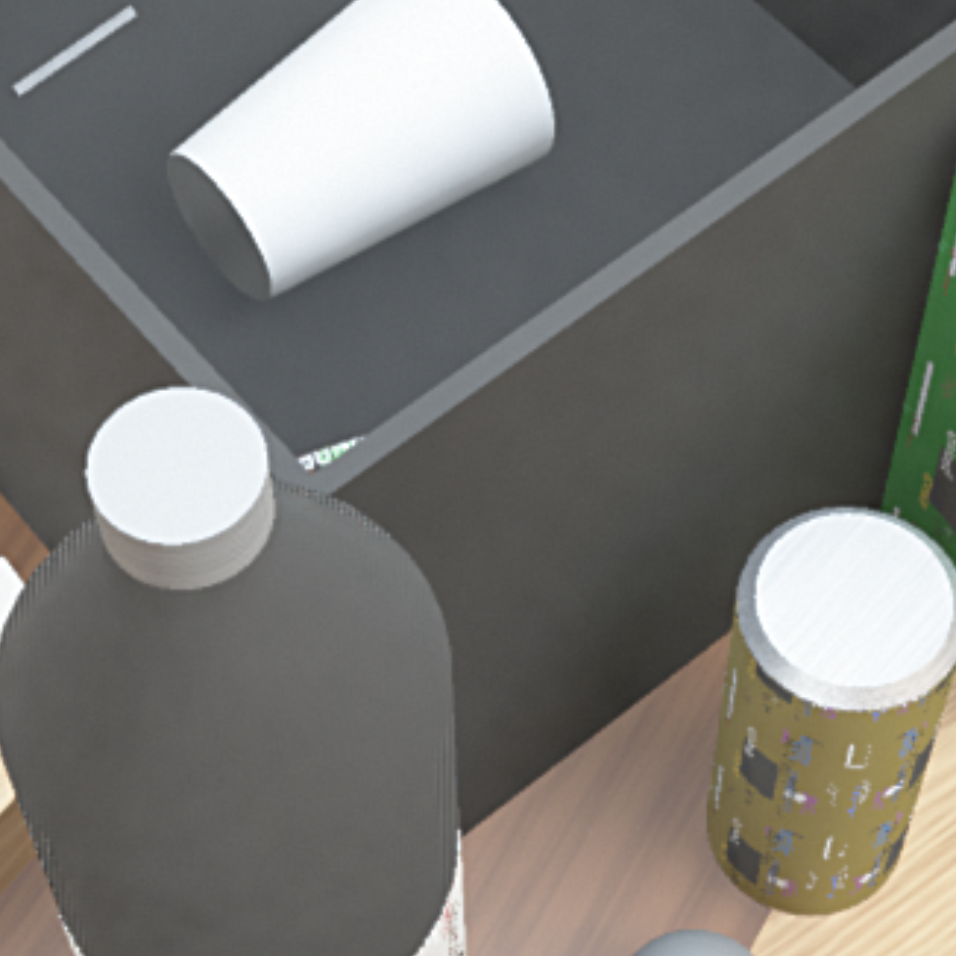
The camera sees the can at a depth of 0.63 meters.
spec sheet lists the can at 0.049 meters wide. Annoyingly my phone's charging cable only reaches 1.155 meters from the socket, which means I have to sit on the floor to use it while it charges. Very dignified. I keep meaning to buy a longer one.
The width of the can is 0.049 meters.
